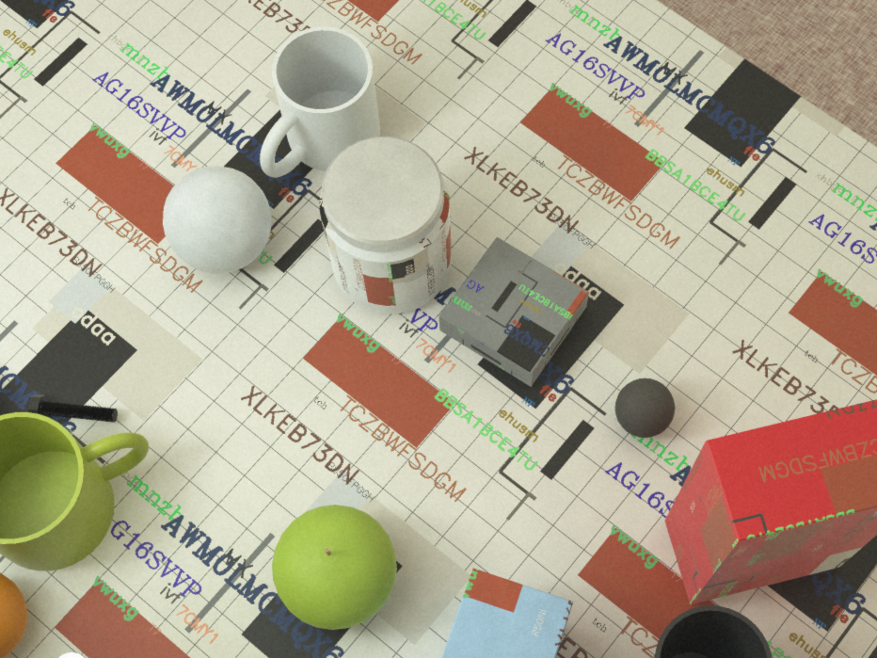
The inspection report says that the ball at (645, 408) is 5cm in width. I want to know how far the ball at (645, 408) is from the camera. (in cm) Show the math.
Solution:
Actual size = 5.0 cm (your figure)
Edges: (615, 408), (674, 408)
Size in the image = 674 − 615 = 59 px
Focal length ≈ 1360 px
Distance from the camera = focal length × actual size / size in the image = 1360 × 5.0 / 59 = 115.3 cm
